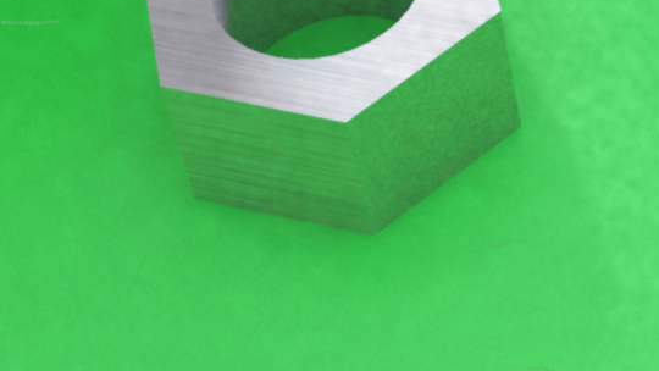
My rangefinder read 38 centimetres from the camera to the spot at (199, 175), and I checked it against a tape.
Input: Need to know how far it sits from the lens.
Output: 38 centimetres
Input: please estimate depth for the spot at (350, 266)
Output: 37.5 centimetres
